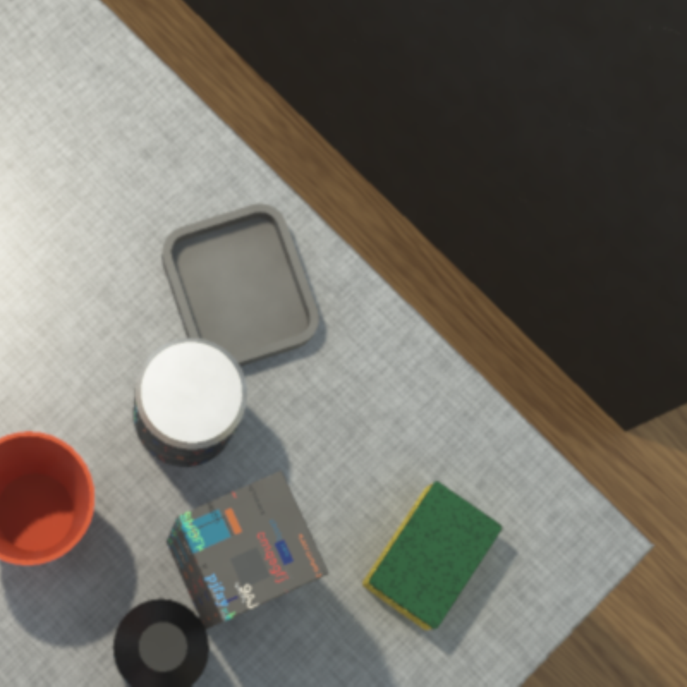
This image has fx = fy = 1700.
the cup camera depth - 121 centimeters
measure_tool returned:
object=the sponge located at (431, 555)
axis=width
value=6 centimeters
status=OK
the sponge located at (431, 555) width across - 6 centimeters
